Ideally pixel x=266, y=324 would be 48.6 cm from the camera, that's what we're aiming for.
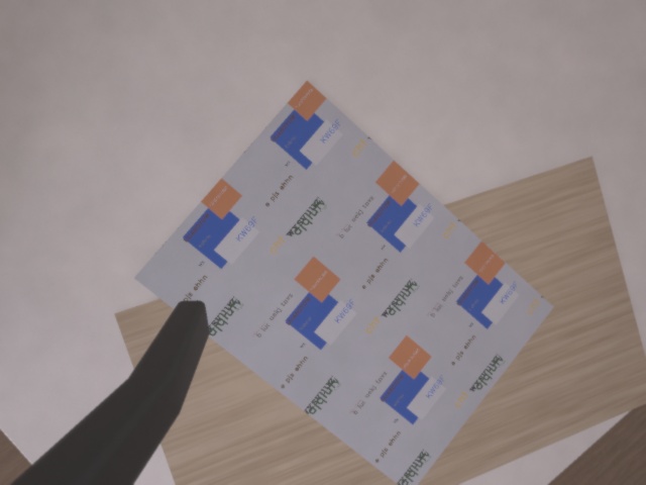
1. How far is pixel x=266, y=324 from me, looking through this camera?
36.2 cm
